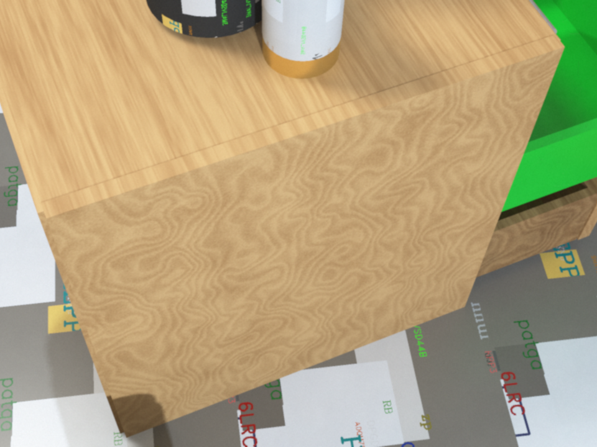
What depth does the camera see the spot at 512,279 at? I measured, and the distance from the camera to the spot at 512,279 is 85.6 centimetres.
No need to estimate: it's 85.6 centimetres.
